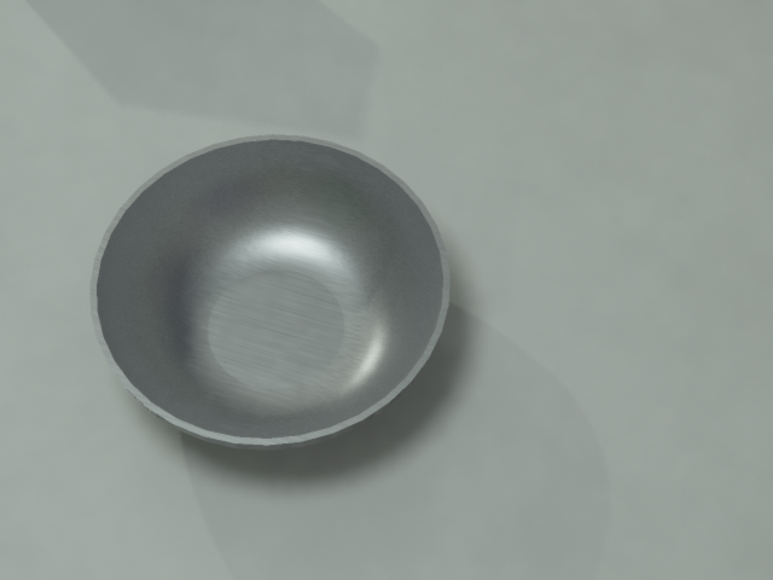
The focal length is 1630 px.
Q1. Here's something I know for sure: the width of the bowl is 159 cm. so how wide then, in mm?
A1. I think there's been a mix-up: it looks like 159mm, not 159 cm.

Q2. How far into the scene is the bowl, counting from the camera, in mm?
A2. 773mm

